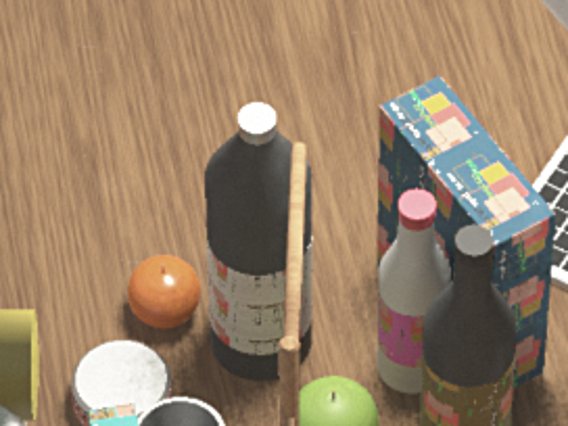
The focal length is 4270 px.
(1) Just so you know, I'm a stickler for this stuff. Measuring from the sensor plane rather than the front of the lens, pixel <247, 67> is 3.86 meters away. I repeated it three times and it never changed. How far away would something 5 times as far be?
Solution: 19.3 meters
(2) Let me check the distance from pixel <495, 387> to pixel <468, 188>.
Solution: about 0.16 meters
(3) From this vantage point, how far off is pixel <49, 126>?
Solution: about 3.82 meters
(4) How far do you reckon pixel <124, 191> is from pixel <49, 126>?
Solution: about 0.1 meters
